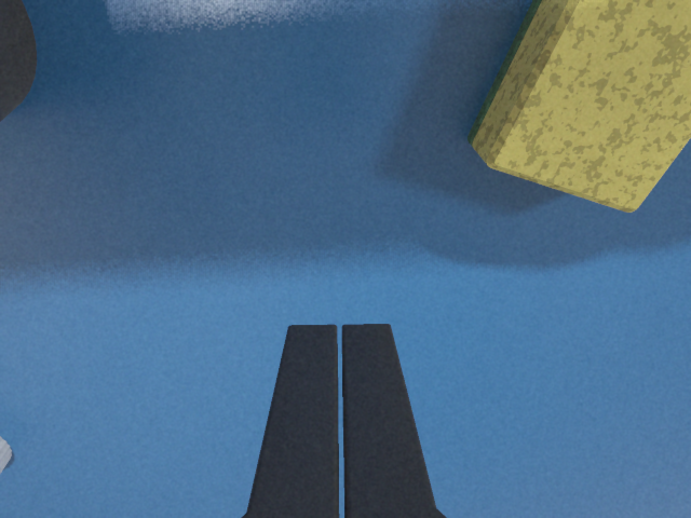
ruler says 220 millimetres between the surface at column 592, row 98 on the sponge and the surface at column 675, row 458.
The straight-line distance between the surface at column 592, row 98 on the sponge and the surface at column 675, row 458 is 220 millimetres.
